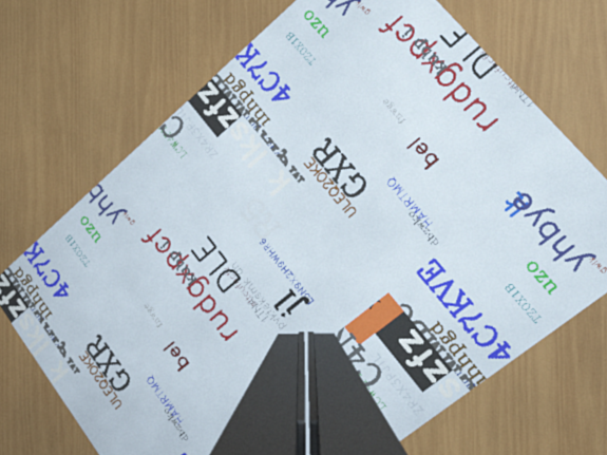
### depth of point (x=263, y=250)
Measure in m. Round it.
Around 0.21 metres.

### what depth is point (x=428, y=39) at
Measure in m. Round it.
Around 0.21 metres.

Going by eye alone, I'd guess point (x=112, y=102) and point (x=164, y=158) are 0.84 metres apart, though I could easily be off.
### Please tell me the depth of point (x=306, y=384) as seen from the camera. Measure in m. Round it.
Around 0.21 metres.

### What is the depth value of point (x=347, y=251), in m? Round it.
Around 0.21 metres.

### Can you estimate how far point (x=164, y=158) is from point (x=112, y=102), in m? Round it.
Around 0.05 metres.

